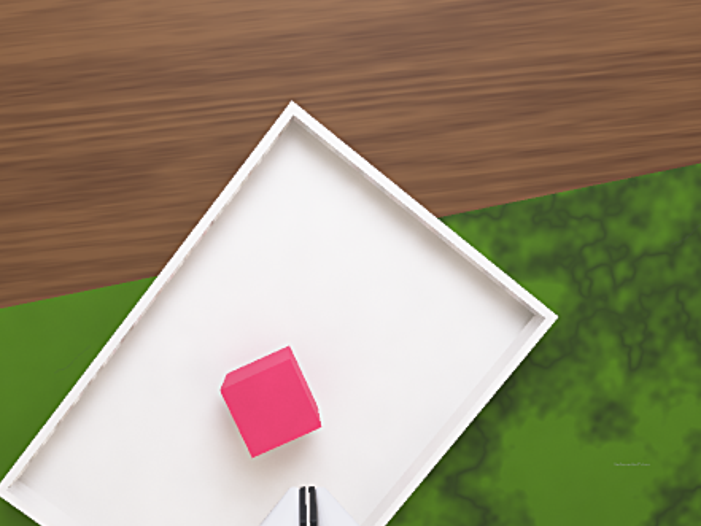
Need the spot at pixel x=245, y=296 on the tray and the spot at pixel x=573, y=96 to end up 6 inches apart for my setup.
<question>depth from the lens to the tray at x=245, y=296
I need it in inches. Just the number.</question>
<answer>11.3</answer>
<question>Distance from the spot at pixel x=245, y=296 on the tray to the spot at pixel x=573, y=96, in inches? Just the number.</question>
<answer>6.8</answer>
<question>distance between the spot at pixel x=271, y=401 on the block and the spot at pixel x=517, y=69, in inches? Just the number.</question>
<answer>7.2</answer>
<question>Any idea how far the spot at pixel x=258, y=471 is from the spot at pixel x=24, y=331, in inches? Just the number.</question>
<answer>5</answer>
